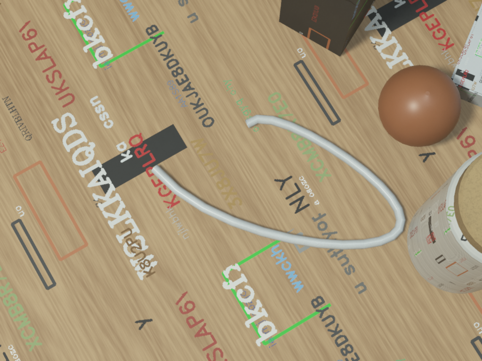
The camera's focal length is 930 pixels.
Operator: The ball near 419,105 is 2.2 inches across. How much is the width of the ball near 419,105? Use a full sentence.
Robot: The ball near 419,105 measures 2.2 inches across.
